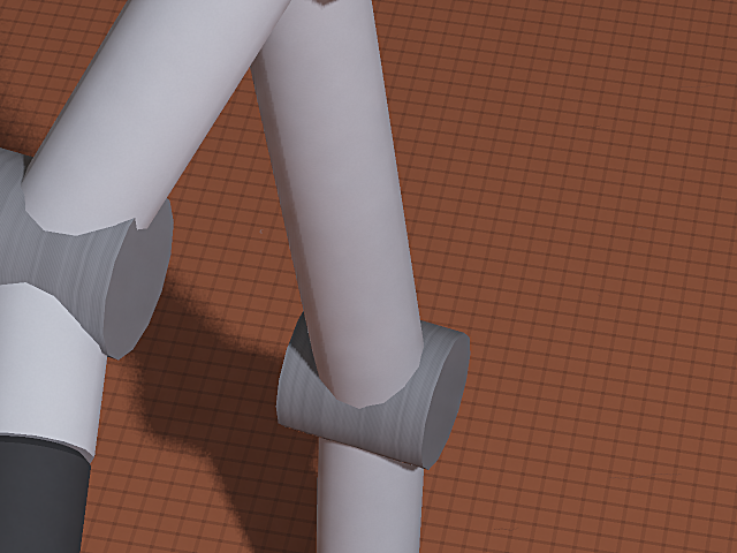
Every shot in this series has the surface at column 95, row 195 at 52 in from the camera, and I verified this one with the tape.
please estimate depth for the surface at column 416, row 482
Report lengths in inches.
66.6

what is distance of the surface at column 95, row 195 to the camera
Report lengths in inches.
52

